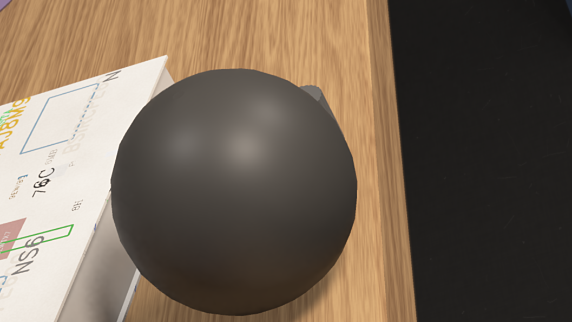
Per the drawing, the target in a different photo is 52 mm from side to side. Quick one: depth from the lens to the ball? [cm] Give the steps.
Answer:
Physical span ≈ 6.5 cm
Opposite edges: (111, 192), (356, 192)
Span in pixels = 356 − 111 = 245 px
Focal length ≈ 1400 px
Distance = focal length × physical span ÷ span in pixels = 1400 × 6.5 ÷ 245 = 37.1 cm
